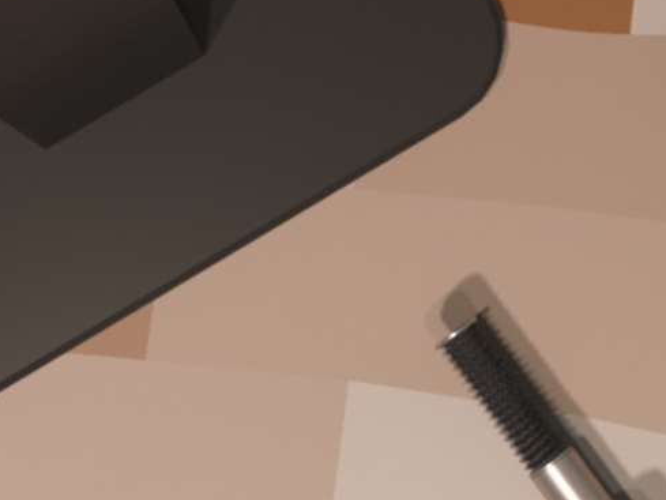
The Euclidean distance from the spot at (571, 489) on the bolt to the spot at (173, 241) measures 14 cm.
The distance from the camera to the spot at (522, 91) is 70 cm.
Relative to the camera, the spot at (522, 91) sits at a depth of 70 cm.
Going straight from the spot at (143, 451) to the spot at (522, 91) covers 16 cm.
